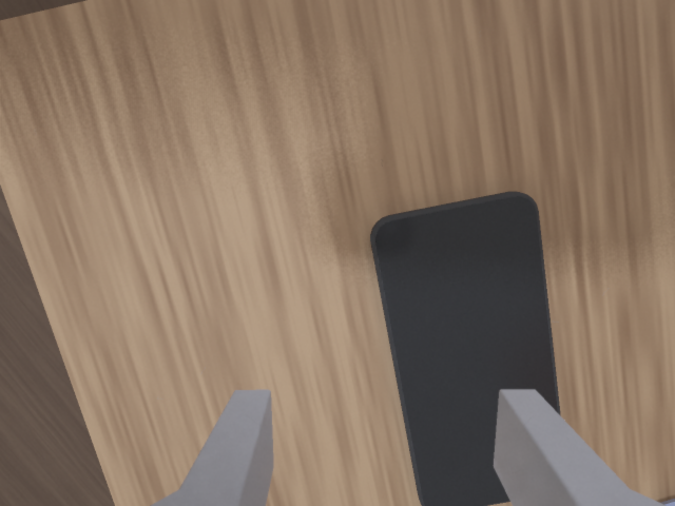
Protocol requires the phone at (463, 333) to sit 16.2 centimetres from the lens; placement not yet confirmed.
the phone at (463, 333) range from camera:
22 centimetres.
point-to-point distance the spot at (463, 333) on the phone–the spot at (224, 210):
12.8 centimetres.
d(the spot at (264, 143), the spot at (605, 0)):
16 centimetres.
